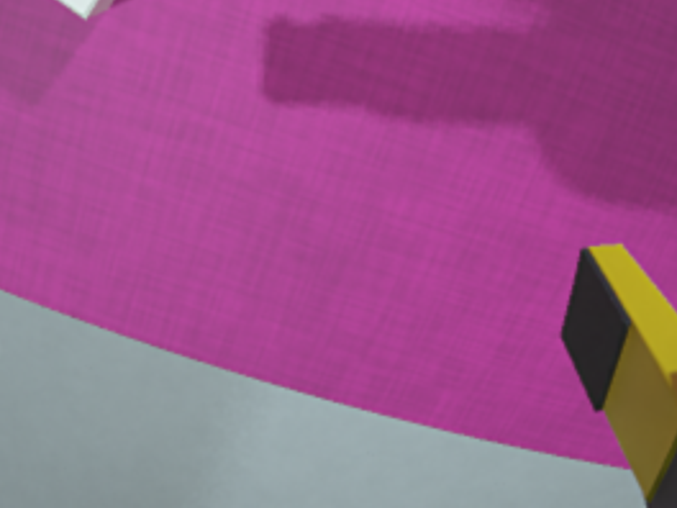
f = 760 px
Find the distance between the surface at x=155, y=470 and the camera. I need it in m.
1.489 meters or so.
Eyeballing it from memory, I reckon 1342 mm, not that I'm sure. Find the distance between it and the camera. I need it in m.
Its depth is about 1.489 meters.
